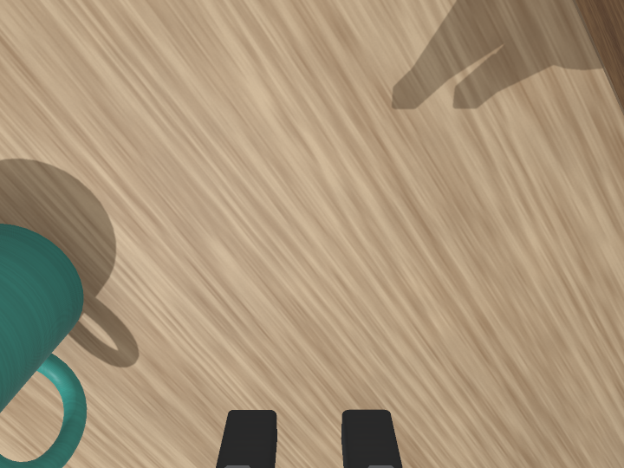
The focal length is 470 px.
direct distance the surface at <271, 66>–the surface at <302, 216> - 7 centimetres
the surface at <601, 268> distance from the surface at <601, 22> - 75.7 centimetres
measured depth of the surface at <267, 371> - 26 centimetres
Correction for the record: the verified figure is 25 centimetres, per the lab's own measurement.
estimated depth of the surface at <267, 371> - 25 centimetres
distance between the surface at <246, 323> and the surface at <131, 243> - 6.8 centimetres
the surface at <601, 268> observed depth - 23.1 centimetres
